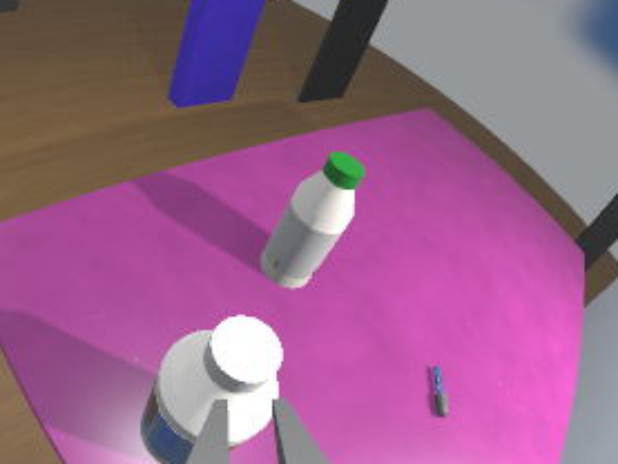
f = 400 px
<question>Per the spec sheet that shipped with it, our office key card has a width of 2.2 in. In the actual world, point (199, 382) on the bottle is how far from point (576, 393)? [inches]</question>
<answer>31.3</answer>
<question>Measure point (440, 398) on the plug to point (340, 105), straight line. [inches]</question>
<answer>97.6</answer>
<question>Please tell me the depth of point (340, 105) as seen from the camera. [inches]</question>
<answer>102.4</answer>
